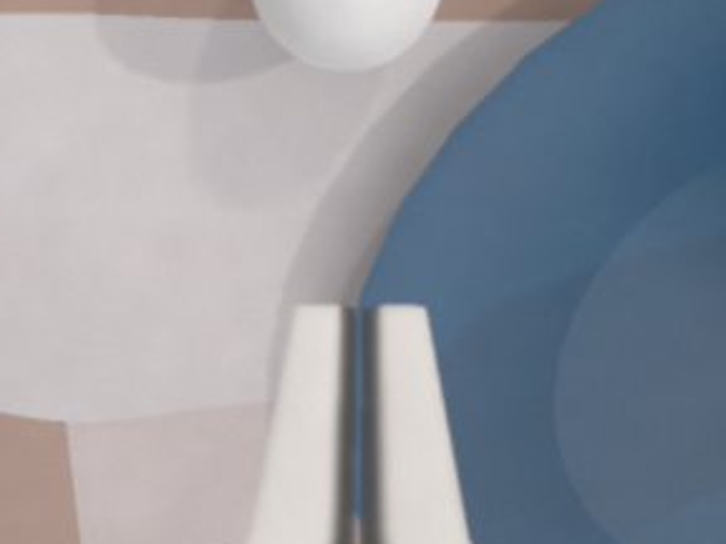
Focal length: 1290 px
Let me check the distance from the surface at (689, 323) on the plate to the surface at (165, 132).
13.8 cm.
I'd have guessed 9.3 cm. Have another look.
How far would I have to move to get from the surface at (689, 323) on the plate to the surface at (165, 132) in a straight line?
13.8 cm.
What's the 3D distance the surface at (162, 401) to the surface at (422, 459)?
24.6 cm.
